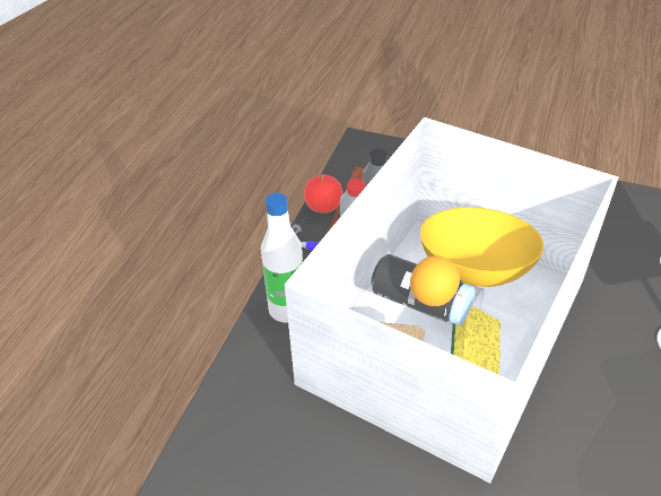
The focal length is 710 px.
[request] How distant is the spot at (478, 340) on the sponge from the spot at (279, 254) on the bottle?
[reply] 302 mm
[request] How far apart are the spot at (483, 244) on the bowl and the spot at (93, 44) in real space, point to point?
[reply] 2676 mm
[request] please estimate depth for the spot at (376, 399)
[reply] 937 mm
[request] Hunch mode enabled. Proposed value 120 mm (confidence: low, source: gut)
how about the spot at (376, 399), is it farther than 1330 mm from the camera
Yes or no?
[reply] no
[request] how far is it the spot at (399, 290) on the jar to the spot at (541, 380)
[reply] 250 mm
